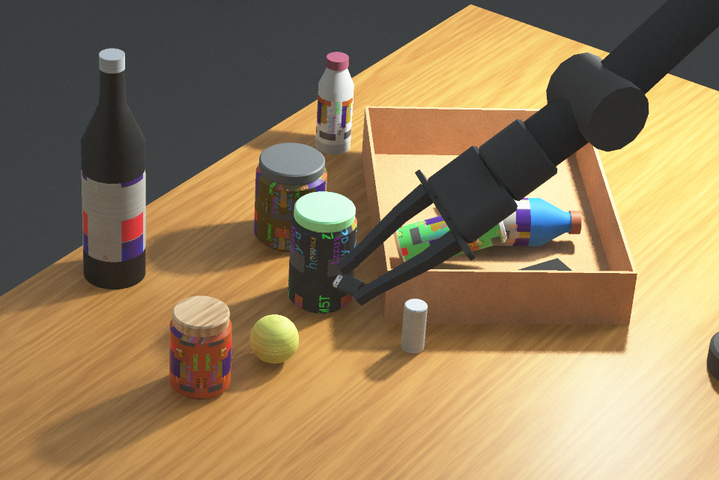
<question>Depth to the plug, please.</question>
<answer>Close to 201 cm.</answer>
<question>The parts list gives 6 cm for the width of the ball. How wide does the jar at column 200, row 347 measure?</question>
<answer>7 cm wide.</answer>
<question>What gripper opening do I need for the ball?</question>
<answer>6 cm, as you mentioned.</answer>
